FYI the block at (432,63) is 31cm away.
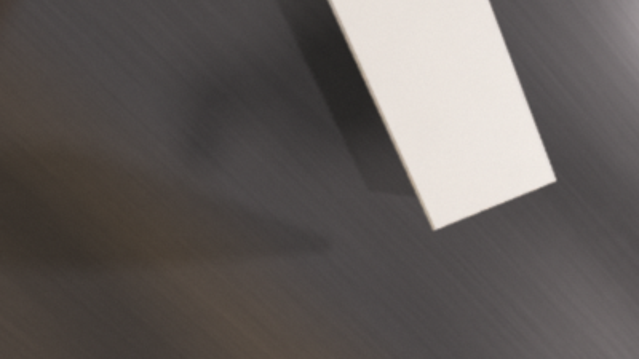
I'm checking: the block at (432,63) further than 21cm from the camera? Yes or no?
yes
